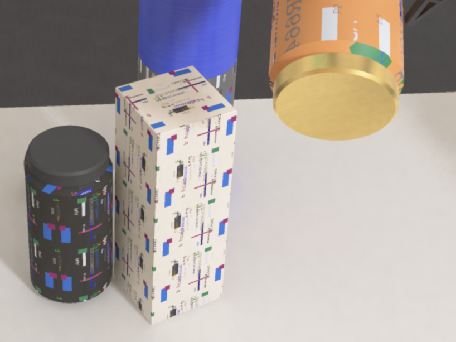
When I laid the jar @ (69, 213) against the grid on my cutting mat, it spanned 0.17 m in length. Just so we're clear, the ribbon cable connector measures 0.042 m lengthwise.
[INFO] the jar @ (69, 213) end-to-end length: 0.17 m
